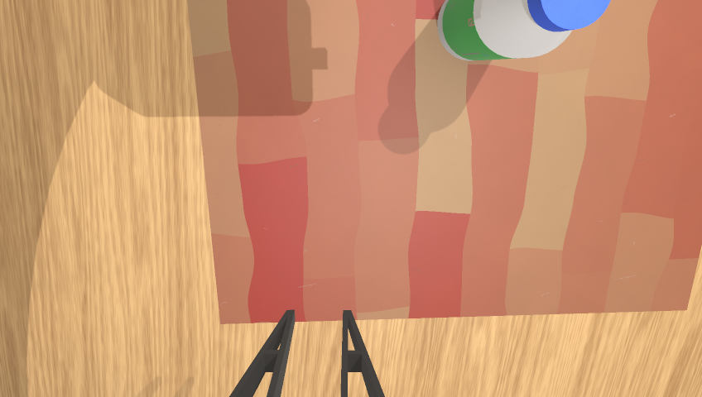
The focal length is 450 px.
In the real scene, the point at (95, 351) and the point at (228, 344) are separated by 11.2 centimetres, point to point.
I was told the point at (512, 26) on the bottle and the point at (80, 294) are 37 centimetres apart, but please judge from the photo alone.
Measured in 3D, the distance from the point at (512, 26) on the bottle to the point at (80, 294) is 36.8 centimetres.
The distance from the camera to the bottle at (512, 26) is 21.1 centimetres.
